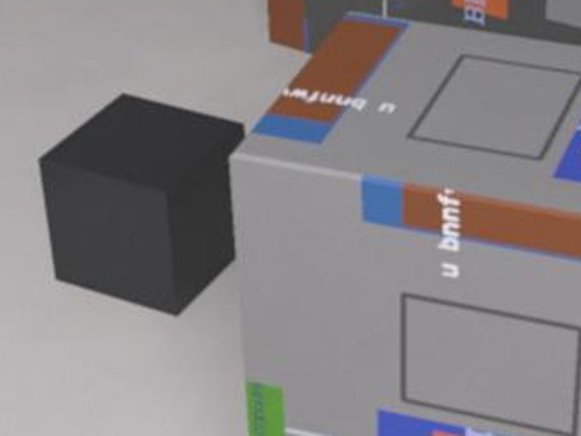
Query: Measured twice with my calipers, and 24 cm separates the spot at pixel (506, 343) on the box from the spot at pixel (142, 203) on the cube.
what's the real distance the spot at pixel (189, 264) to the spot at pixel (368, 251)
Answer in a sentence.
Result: A string stretched from the spot at pixel (189, 264) to the spot at pixel (368, 251) would measure 24.3 cm.
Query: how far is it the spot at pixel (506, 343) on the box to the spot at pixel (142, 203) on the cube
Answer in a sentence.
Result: In the real scene, the spot at pixel (506, 343) on the box and the spot at pixel (142, 203) on the cube are separated by 24 cm, point to point.
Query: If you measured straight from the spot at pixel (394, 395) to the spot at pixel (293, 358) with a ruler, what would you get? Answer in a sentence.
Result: A string stretched from the spot at pixel (394, 395) to the spot at pixel (293, 358) would measure 2.2 cm.
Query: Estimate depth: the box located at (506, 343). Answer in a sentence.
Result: The scene depth at the box located at (506, 343) is 32.4 cm.
